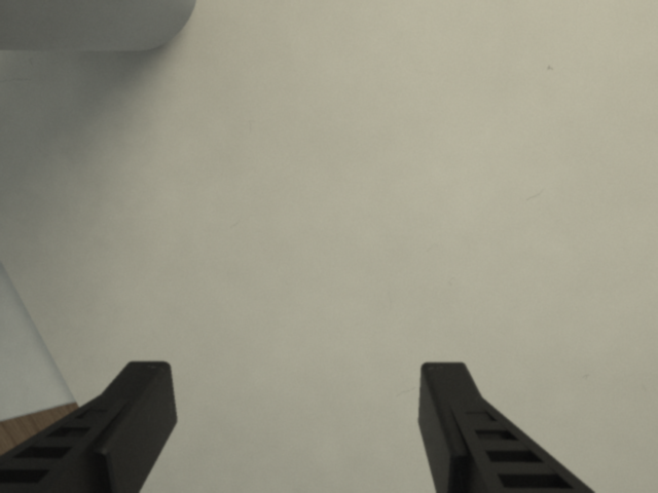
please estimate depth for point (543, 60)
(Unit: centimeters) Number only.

16.8

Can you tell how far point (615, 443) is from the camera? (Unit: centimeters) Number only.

21.9

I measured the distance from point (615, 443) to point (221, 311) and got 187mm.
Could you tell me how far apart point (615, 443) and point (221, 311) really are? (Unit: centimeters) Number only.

18.7

